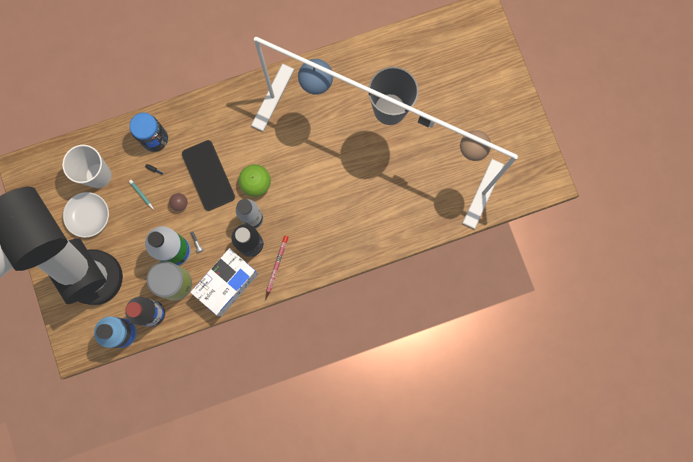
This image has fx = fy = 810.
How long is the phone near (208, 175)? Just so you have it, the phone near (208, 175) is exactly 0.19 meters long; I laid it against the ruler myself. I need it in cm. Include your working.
Actual span ≈ 19.0 cm (from the question)
There's nothing to calculate: the length is 19.0 cm.
